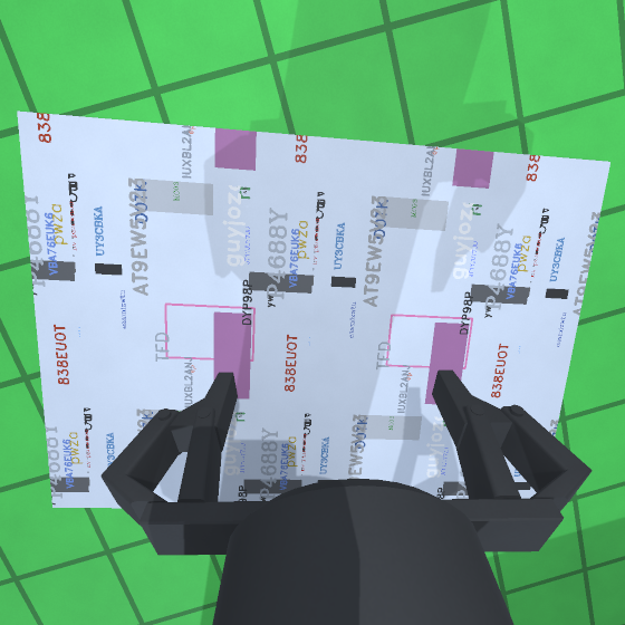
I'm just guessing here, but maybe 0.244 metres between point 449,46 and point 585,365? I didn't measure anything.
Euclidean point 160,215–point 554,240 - 0.21 metres
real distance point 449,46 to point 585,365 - 0.19 metres
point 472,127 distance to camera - 0.16 metres
